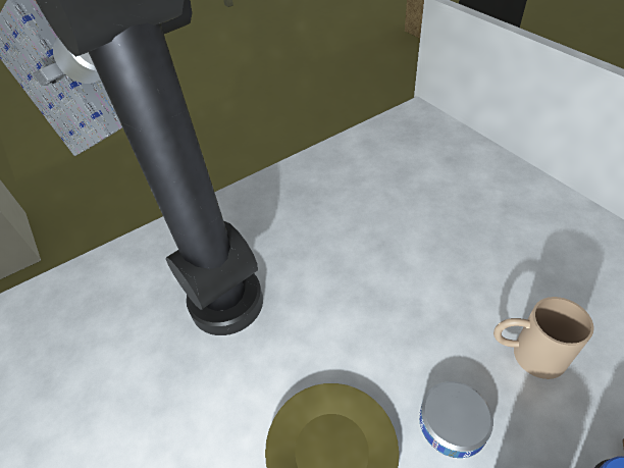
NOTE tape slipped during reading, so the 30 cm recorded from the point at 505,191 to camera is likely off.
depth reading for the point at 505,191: 85 cm
